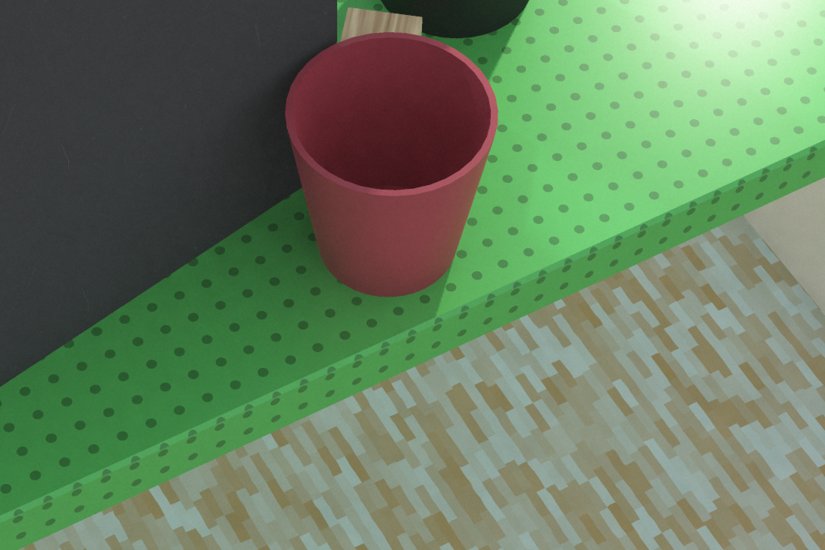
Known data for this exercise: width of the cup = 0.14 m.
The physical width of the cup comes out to 0.14 m.
